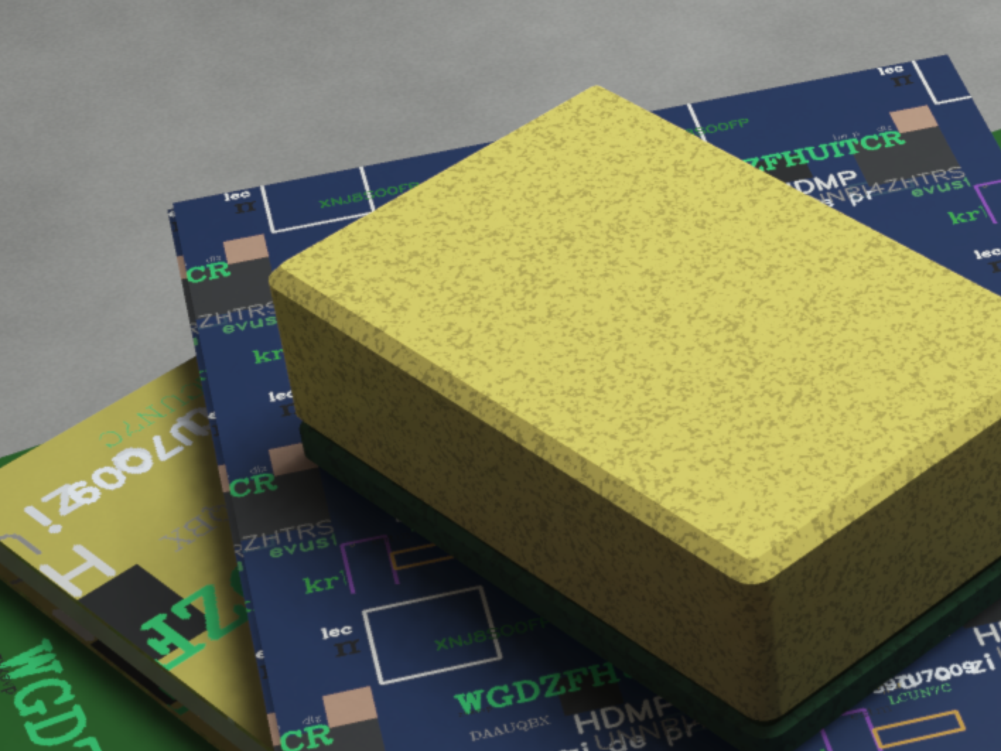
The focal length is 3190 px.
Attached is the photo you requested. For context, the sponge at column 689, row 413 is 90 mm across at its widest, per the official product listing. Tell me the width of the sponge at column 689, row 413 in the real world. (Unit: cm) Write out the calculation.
Real span ≈ 9.0 cm (from the question)
There's nothing to calculate: the width is 9.0 cm.
